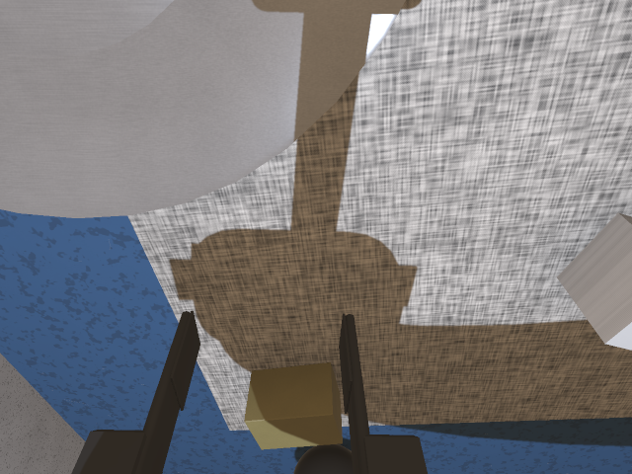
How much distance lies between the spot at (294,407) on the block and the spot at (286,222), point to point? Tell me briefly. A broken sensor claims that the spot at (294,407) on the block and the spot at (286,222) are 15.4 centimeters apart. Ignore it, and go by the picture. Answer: Estimated: 11.3 centimeters.
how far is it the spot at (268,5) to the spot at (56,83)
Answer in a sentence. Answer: It comes to 8.1 centimeters.
